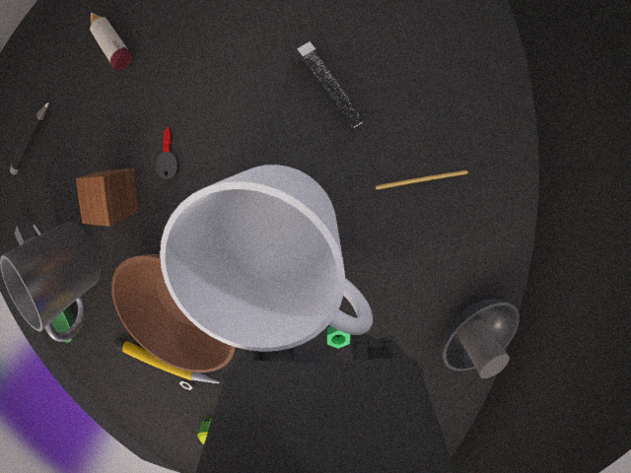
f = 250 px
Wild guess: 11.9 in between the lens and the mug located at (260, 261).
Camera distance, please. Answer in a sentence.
The camera depth at the mug located at (260, 261) is 7.4 in.

